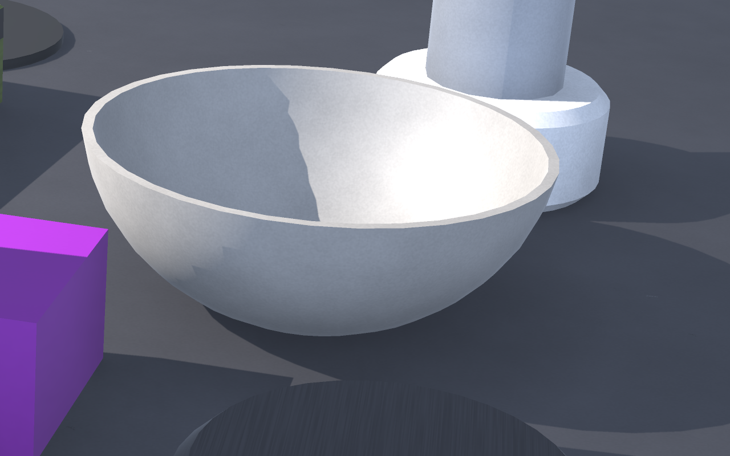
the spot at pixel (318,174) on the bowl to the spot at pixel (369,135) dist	0.02 meters
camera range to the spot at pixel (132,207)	0.447 meters
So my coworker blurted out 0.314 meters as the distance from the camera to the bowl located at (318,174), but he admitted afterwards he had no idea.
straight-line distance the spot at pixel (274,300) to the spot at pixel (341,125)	0.113 meters
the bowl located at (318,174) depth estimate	0.542 meters
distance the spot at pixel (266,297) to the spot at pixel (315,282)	0.015 meters
